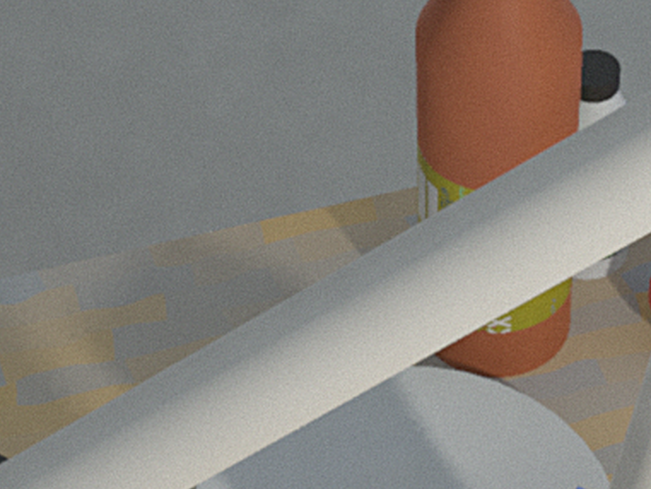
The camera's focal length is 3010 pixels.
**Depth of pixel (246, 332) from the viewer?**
around 1.063 m

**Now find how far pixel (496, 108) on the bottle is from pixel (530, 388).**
around 0.22 m

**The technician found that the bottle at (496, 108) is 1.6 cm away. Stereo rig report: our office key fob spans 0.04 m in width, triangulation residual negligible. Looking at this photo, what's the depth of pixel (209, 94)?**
around 3.023 m

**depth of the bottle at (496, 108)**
1.6 cm can't be right. It looks like about 1.568 m.

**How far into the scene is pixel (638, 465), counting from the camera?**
around 1.137 m

